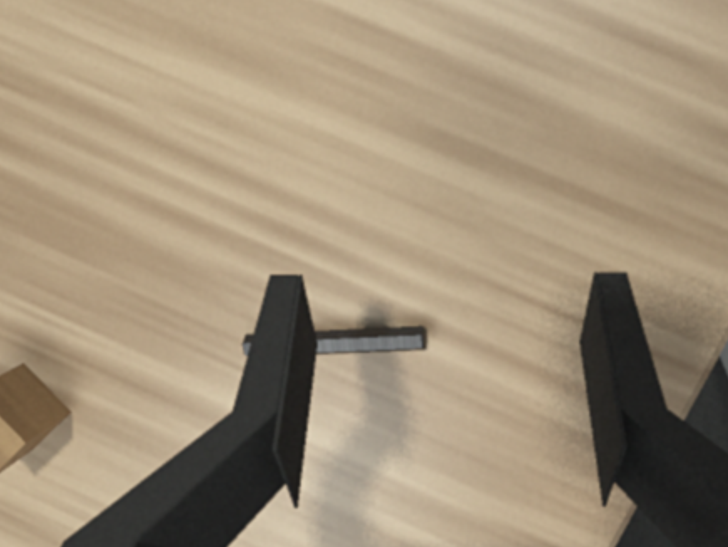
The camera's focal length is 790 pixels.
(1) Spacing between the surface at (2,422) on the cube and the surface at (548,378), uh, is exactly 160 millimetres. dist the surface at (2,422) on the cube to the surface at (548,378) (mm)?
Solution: 160 millimetres
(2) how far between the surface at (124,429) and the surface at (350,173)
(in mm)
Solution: 114 millimetres
